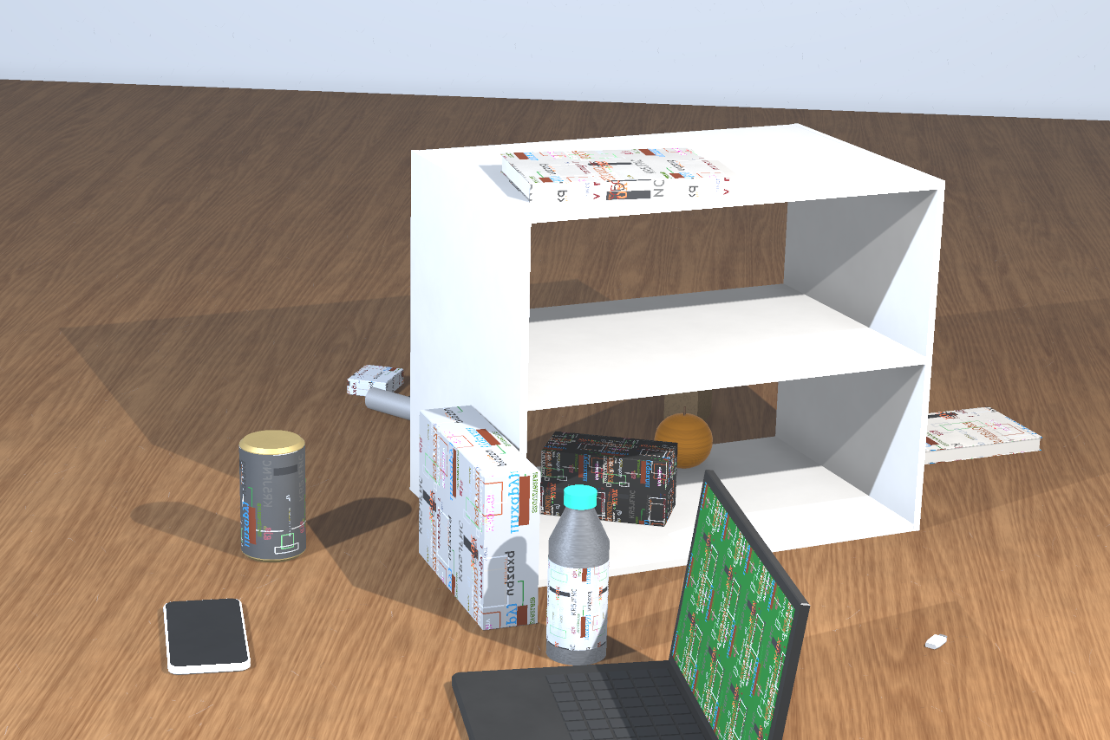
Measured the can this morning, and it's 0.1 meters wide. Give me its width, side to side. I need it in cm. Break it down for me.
Physical span ≈ 10.0 cm (your figure)
So the width is 10.0 cm.
